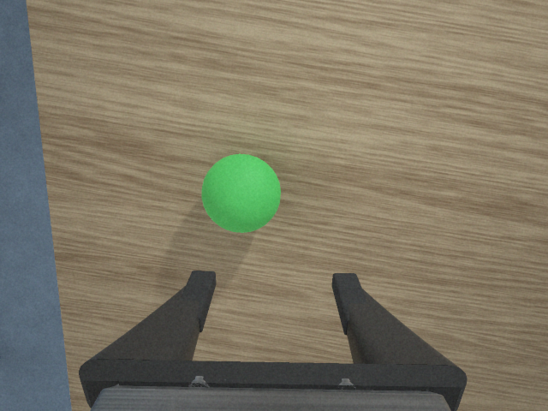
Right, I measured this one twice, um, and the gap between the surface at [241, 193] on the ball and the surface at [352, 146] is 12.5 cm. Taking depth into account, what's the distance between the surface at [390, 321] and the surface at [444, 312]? around 32.2 cm
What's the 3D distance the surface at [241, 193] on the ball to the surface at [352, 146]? 12.5 cm
